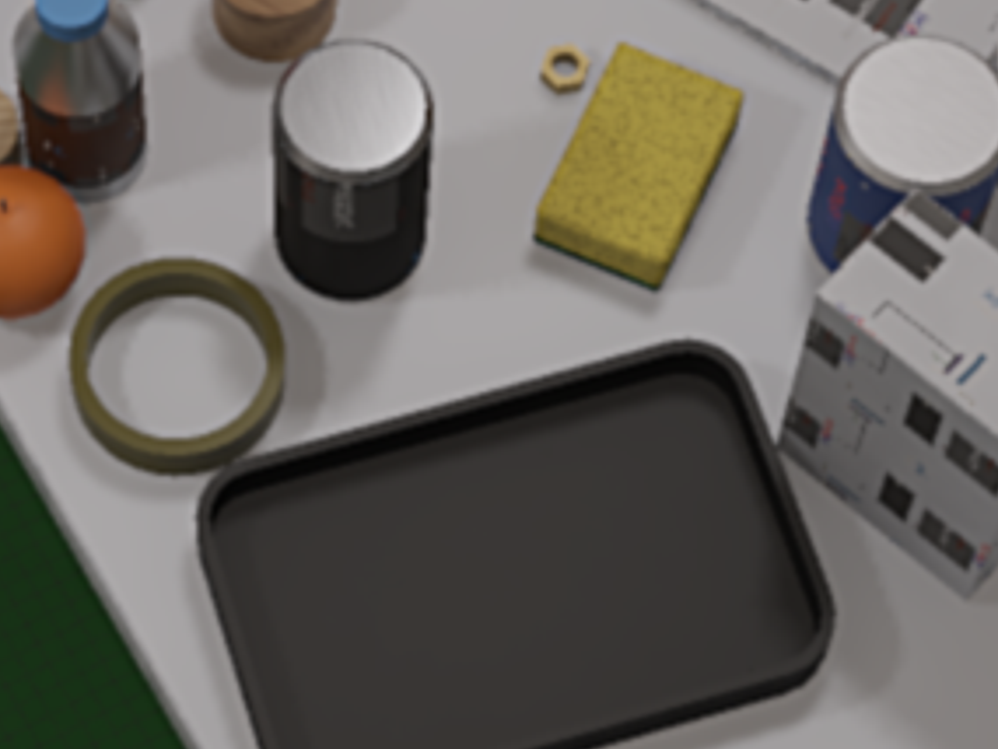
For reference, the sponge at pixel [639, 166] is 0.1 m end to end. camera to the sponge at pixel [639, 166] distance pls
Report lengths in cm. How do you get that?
Real span ≈ 10.0 cm (from the question)
Opposite edges: (591, 264), (683, 68)
Apparent span = √((683 − 591)² + (264 − 68)²) = 217 px
Focal length ≈ 4070 px
Depth = focal length × real span ÷ apparent span = 4070 × 10.0 ÷ 217 = 187.6 cm
